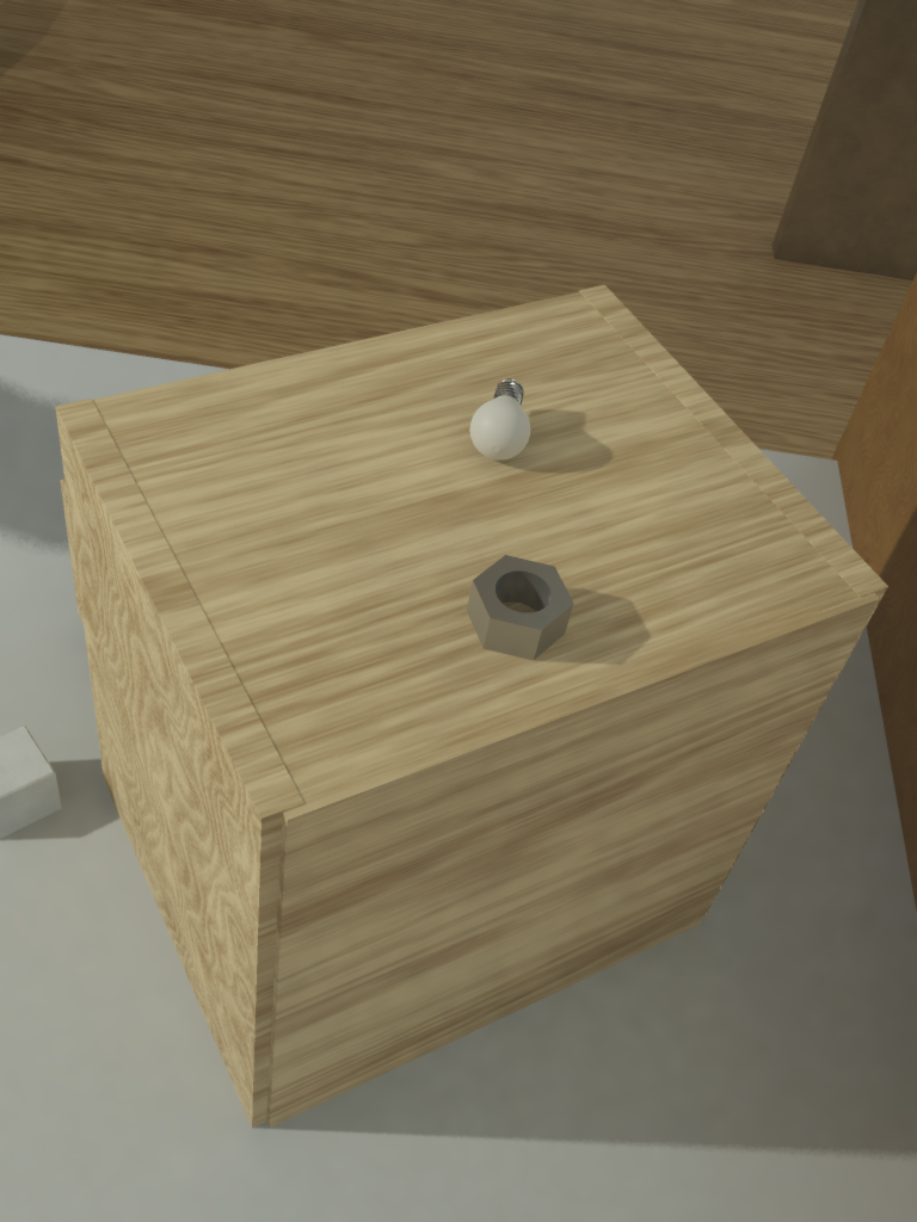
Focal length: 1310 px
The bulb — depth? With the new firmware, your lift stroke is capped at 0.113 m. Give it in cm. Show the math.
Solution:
Real size ≈ 2.2 cm
Edges: (472, 420), (528, 420)
Size in pixels = 528 − 472 = 56 px
Depth = focal length × real size / size in pixels = 1310 × 2.2 / 56 = 51.5 cm
